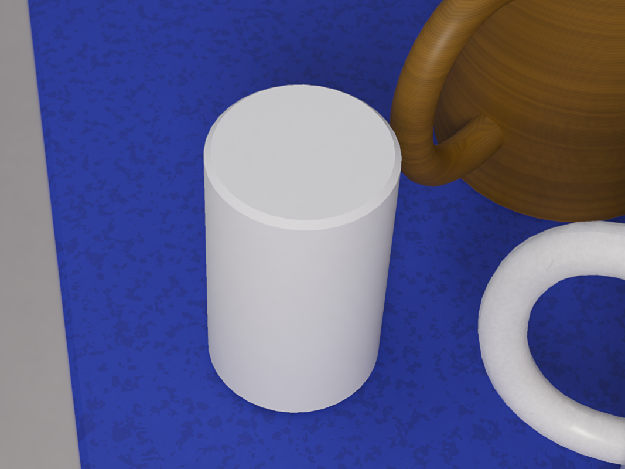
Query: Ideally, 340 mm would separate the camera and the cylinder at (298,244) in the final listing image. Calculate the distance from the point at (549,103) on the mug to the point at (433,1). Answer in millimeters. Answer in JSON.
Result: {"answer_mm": 94}
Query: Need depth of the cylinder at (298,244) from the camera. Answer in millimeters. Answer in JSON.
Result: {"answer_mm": 304}
